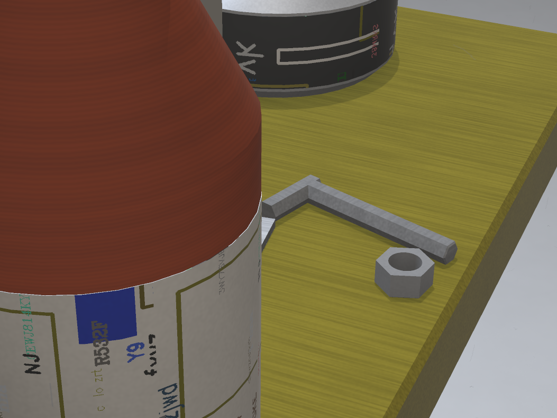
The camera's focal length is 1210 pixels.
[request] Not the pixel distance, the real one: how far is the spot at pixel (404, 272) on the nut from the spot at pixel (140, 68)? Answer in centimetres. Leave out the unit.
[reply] 15.6
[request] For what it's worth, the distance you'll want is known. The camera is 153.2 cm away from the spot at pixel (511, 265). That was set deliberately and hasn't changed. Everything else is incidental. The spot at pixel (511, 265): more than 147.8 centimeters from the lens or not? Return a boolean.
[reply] True
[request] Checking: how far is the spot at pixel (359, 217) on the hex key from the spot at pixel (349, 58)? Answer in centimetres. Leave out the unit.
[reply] 9.3
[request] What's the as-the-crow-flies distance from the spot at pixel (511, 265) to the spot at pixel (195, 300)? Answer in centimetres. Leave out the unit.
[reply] 138.7
